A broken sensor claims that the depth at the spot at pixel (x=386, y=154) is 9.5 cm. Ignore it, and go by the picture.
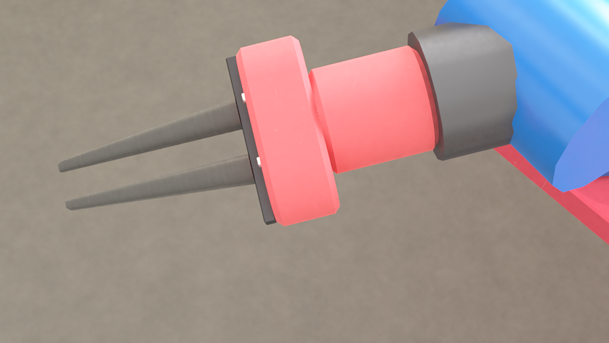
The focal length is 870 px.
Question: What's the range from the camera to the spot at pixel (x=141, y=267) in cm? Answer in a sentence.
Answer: The camera depth at the spot at pixel (x=141, y=267) is 168.5 cm.

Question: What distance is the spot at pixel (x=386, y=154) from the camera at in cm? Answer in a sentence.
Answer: In camera coordinates, the spot at pixel (x=386, y=154) has a depth of 44.6 cm.

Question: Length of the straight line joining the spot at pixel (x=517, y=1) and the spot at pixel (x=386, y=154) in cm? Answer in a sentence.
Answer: The vector from the spot at pixel (x=517, y=1) to the spot at pixel (x=386, y=154) has a length of 9.9 cm.

